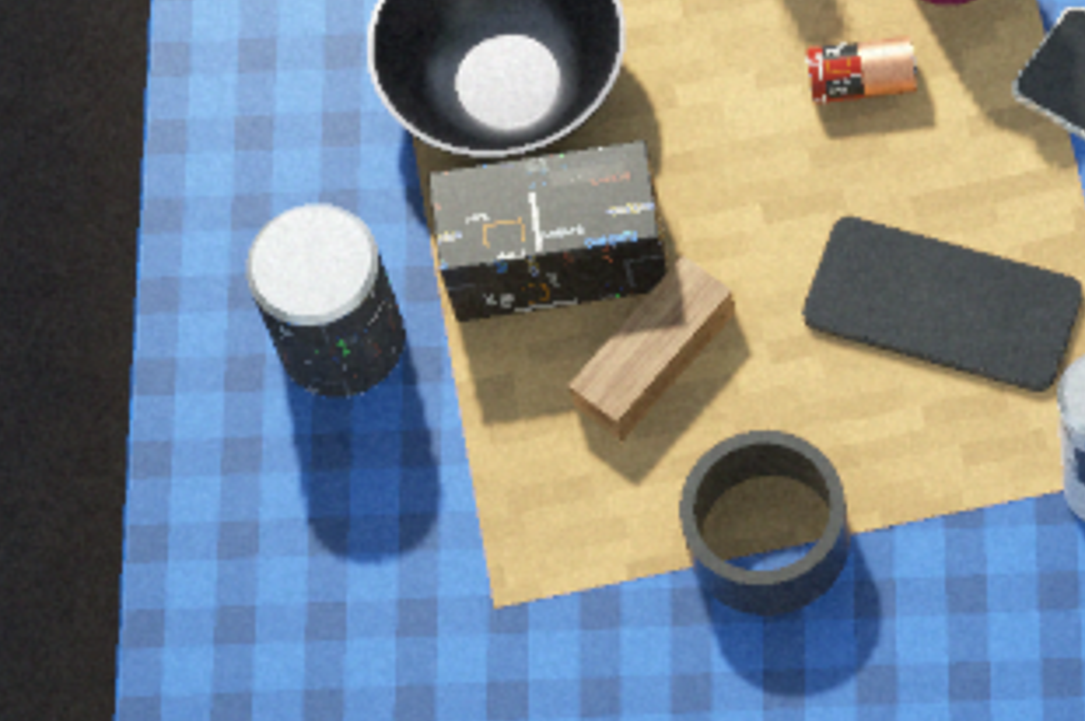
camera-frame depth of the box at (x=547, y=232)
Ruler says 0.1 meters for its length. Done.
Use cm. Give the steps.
Real size = 10.0 cm (from the question)
Edges: (439, 248), (661, 214)
Size in the image = √((661 - 439)² + (248 - 214)²) = 225 px
Focal length ≈ 4840 px
Distance from the camera = focal length · real size / size in the image = 4840 · 10.0 / 225 = 215.1 cm
